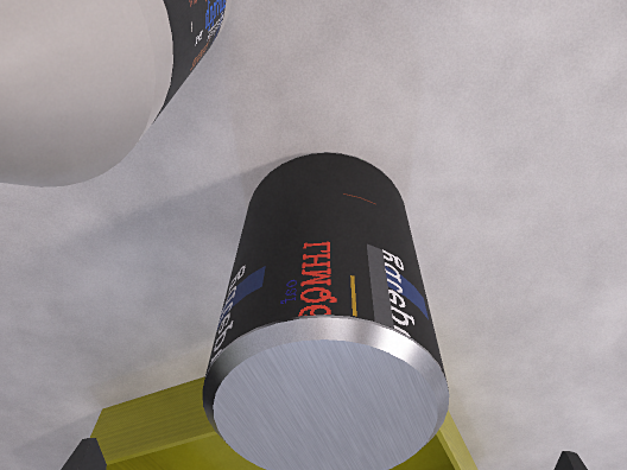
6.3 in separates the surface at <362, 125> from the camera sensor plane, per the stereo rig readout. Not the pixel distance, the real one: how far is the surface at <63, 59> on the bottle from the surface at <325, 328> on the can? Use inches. 2.5
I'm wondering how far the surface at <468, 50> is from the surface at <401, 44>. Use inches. 0.8
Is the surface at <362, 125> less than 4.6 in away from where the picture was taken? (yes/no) no
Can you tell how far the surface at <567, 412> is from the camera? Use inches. 9.3
